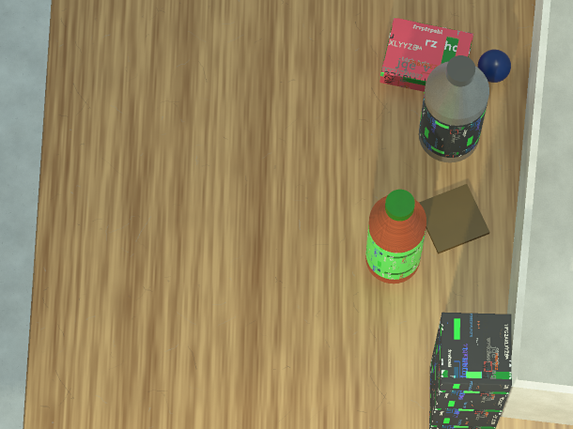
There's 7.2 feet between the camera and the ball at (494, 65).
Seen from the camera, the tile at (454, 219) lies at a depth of 7.1 feet.
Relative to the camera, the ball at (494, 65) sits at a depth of 7.2 feet.
